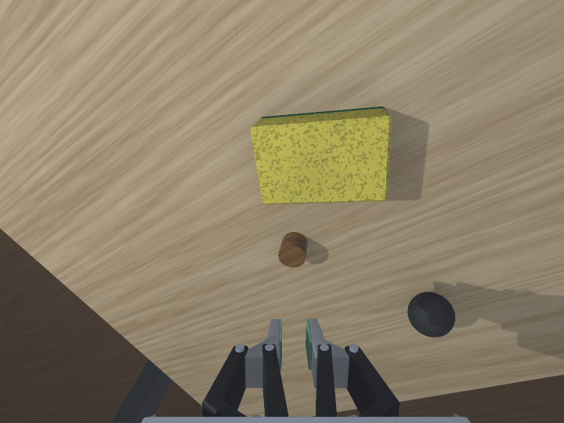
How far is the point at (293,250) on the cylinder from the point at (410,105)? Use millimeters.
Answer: A straight line from the point at (293,250) on the cylinder to the point at (410,105) would be 158 millimeters long.
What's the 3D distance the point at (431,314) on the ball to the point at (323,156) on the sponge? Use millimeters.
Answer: Between the point at (431,314) on the ball and the point at (323,156) on the sponge, the distance is 185 millimeters.
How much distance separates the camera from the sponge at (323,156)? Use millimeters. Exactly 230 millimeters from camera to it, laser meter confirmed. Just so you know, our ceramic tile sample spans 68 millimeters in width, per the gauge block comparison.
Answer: The distance between the lens and the sponge at (323,156) is 230 millimeters.
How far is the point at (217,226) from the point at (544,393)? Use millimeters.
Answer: As the crow flies, the point at (217,226) to the point at (544,393) is 1795 millimeters.
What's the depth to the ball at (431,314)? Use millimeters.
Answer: The distance from the camera to the ball at (431,314) is 289 millimeters.
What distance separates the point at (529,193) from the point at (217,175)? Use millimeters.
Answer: The distance from the point at (529,193) to the point at (217,175) is 272 millimeters.
